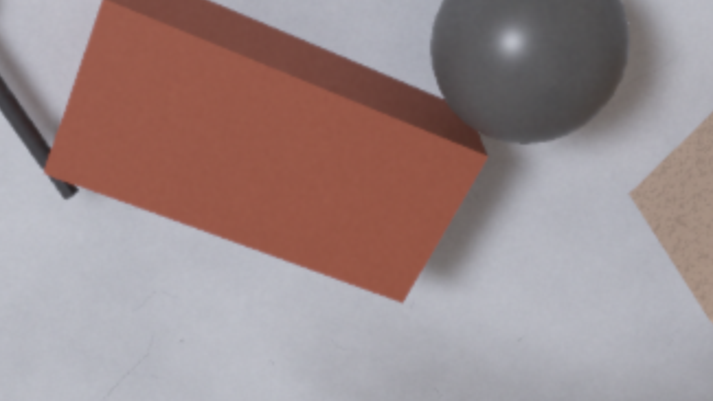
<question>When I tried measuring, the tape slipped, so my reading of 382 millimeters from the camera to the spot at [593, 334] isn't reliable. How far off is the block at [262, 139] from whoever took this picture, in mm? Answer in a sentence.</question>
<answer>The camera is 225 millimeters from the block at [262, 139].</answer>
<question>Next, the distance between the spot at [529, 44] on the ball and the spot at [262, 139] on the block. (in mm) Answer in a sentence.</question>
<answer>It's about 61 millimeters.</answer>
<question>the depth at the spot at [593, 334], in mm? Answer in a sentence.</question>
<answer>The camera is 291 millimeters from the spot at [593, 334].</answer>
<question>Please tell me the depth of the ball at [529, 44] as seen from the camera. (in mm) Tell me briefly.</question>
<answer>205 millimeters or so.</answer>
